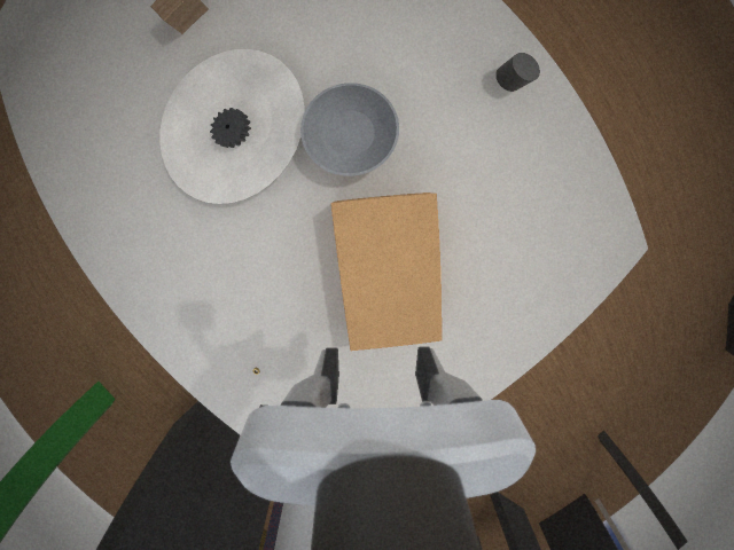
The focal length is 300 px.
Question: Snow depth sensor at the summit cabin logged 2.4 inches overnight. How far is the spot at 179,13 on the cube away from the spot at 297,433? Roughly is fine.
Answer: ~19 inches

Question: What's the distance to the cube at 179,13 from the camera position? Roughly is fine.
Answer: ~9 inches

